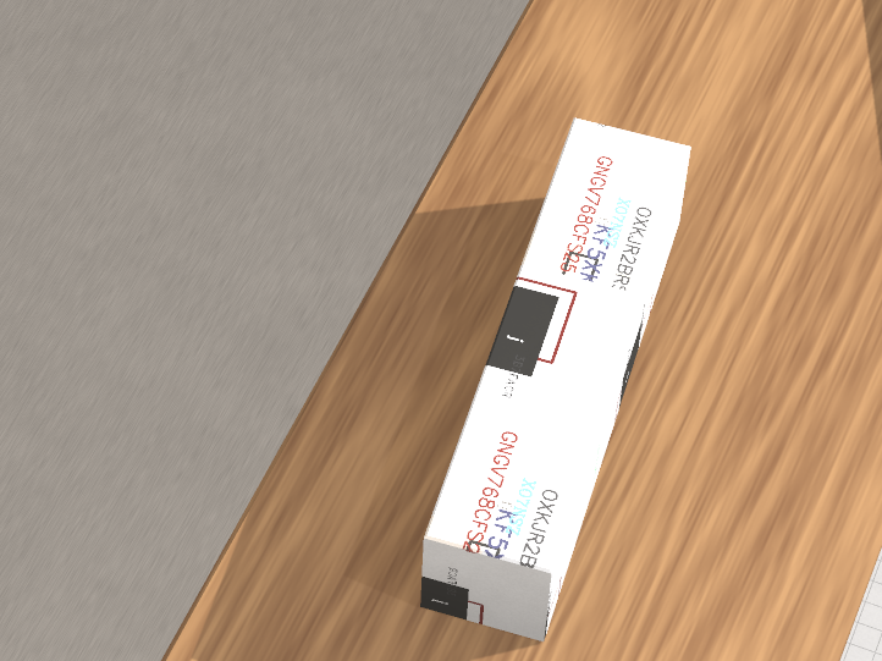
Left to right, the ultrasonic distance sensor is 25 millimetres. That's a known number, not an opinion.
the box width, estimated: 45 millimetres.
